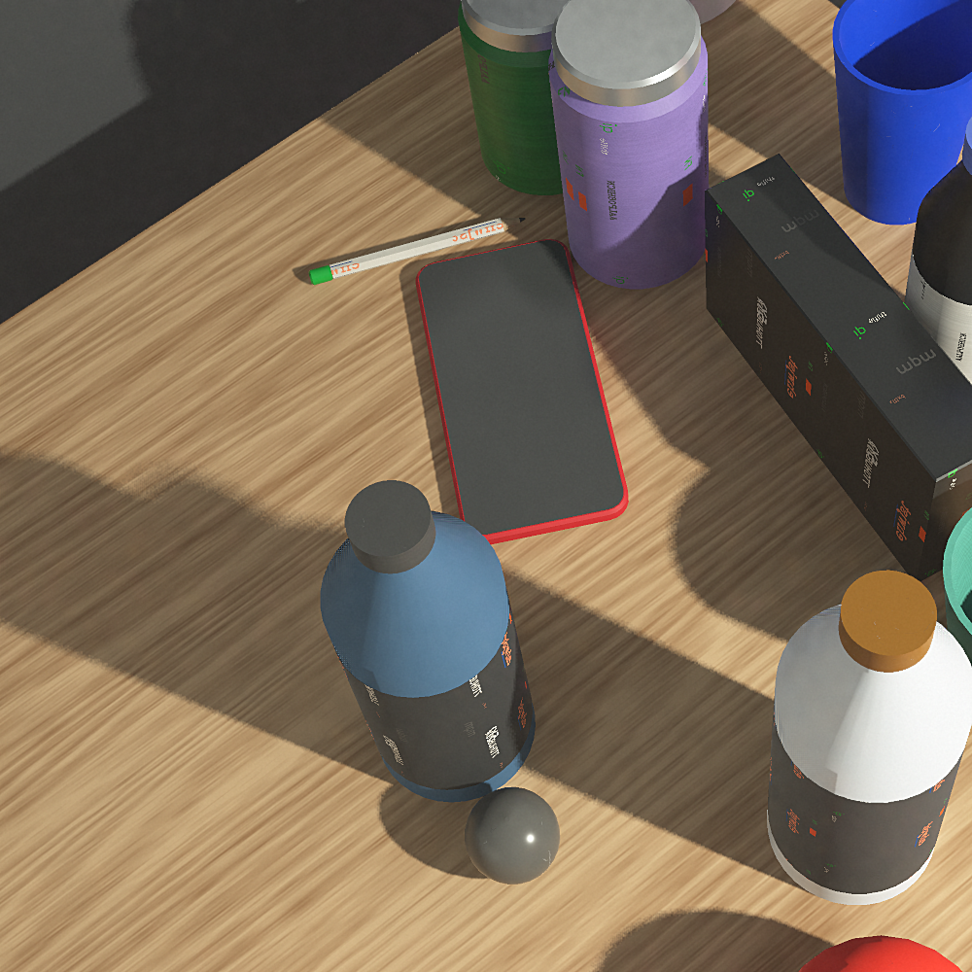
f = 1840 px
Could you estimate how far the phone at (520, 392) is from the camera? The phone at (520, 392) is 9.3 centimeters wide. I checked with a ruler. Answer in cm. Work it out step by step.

Actual size ≈ 9.3 cm (your figure)
Opposite edges: (439, 408), (599, 375)
Size in the image = sqrt((599 - 439)^2 + (408 - 375)^2) = 163 px
Depth = focal length * actual size / size in the image = 1840 * 9.3 / 163 = 105.0 cm
